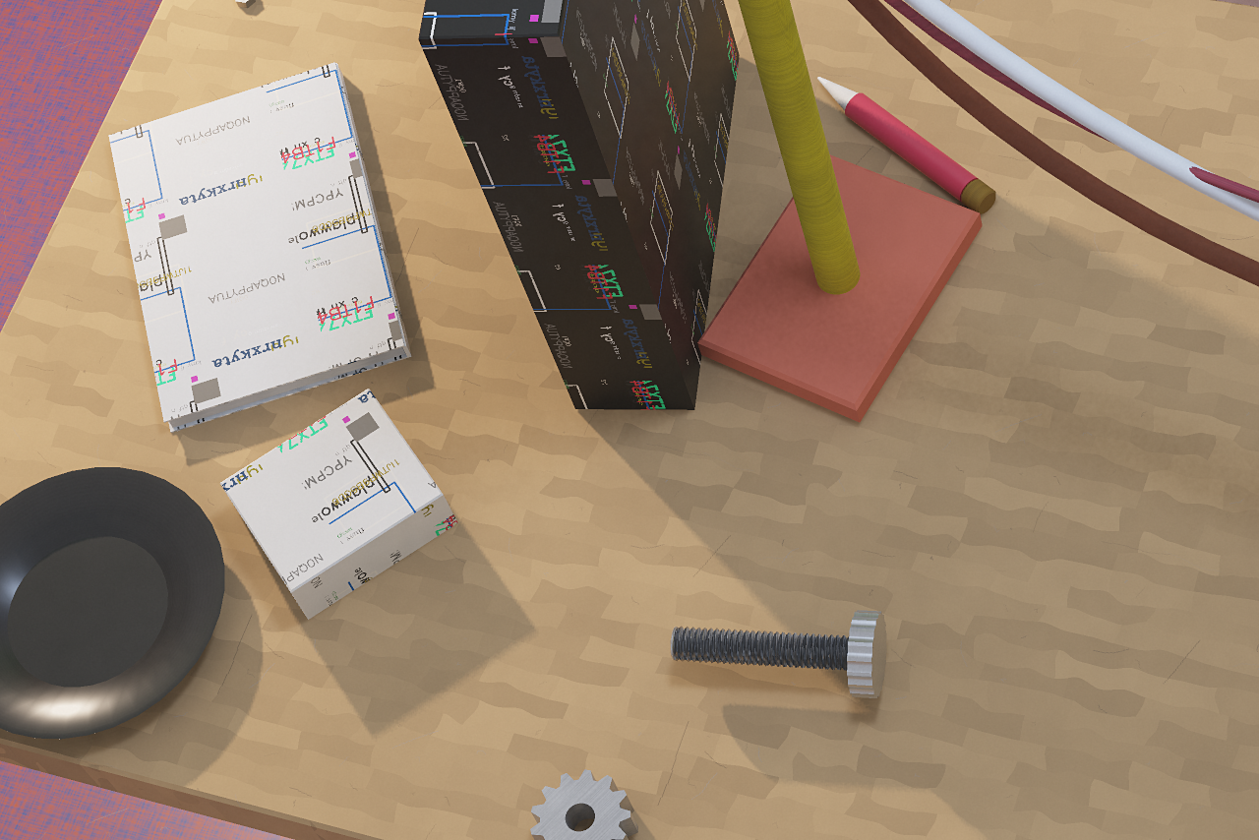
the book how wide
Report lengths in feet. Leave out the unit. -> 0.4
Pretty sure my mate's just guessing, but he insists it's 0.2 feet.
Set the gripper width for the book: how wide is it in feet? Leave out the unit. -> 0.4
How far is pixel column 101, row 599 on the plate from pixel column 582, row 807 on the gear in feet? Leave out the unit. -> 0.9
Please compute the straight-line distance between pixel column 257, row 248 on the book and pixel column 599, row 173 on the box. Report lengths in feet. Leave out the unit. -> 1
